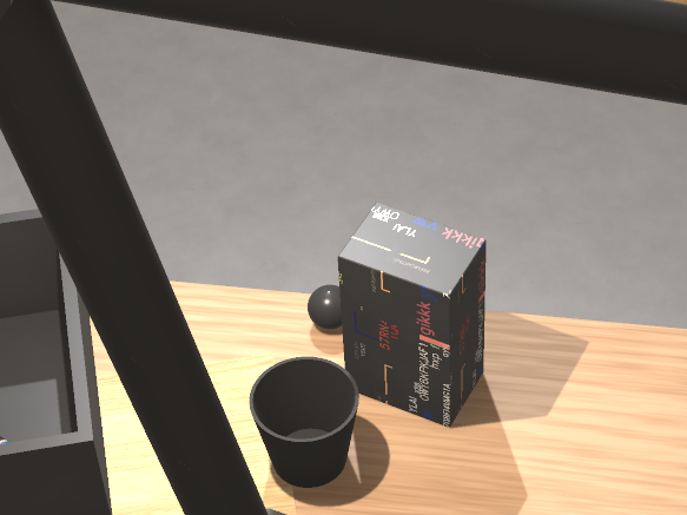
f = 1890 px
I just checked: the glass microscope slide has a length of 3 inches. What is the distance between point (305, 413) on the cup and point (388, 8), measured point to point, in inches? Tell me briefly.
From point (305, 413) on the cup to point (388, 8) it is 26.4 inches.
